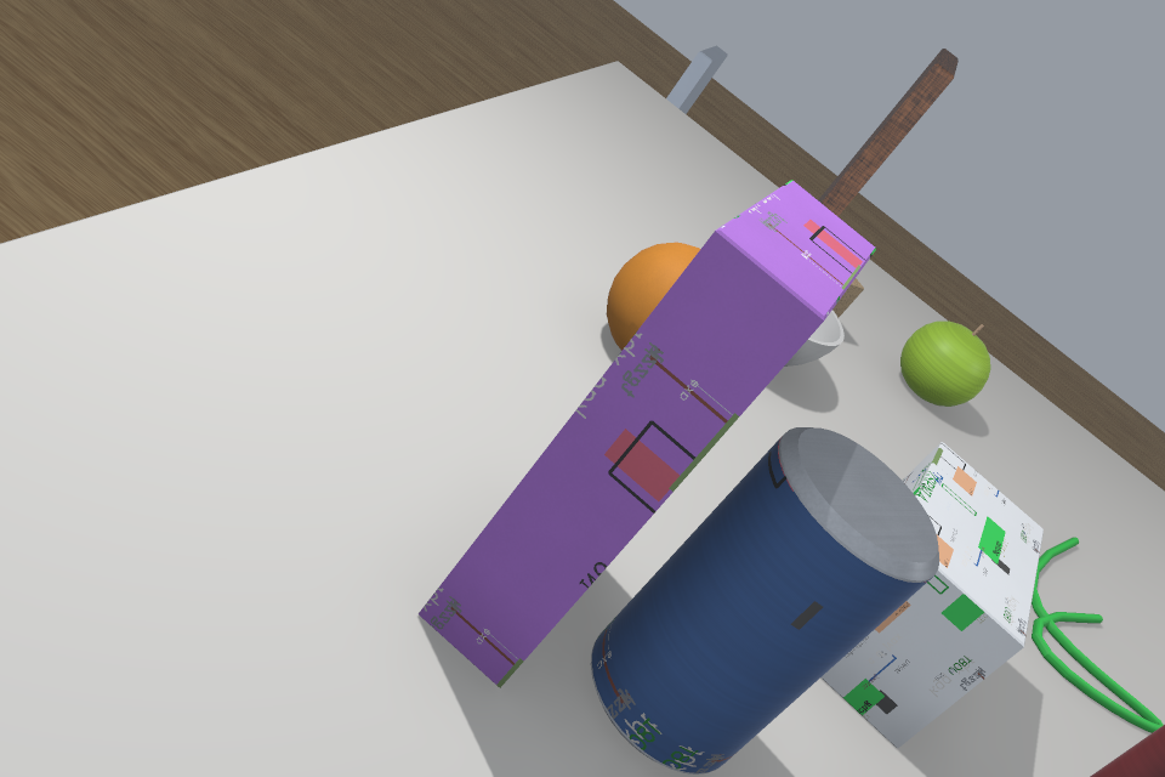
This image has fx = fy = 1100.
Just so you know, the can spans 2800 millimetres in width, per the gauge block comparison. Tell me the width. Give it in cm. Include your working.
2800 millimetres can't be right, so I'll go by the picture.
Distance ≈ 37.2 cm
Edges: (690, 536), (826, 672)
Size in pixels = √((826 − 690)² + (672 − 536)²) = 192 px
Real size = distance × size in pixels / focal length = 37.2 × 192 / 1100 = 6.5 cm
